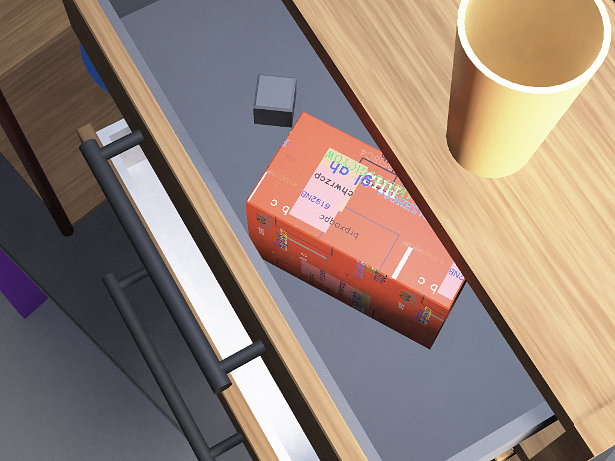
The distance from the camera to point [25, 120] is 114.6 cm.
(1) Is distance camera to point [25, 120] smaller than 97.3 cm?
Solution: nope
